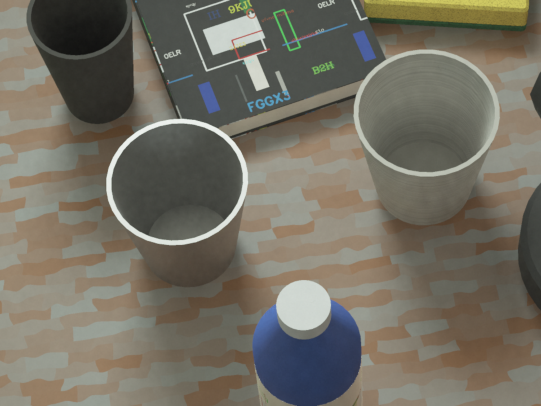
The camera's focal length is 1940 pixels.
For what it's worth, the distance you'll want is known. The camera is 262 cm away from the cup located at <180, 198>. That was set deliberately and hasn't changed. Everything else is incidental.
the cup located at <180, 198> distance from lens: 262 cm
